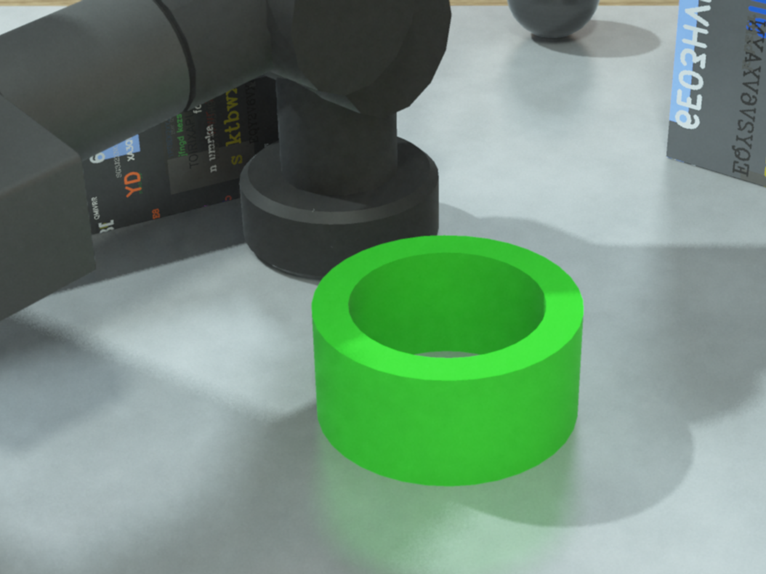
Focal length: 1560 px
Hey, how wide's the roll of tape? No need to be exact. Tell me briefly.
Probably around 10 cm.
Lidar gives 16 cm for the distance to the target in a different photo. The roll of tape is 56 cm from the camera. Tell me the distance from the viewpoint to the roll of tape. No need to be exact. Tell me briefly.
The camera is 56 cm from the roll of tape.
